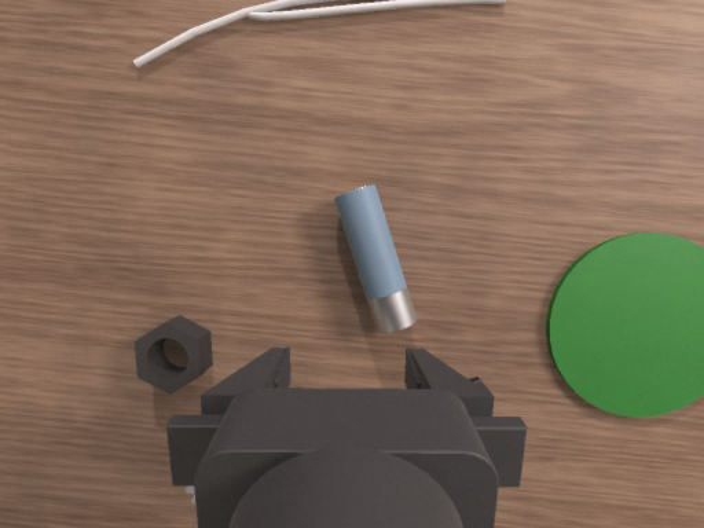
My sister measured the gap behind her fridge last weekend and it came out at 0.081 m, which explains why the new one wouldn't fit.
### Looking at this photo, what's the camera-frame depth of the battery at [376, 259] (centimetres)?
roughly 19 cm

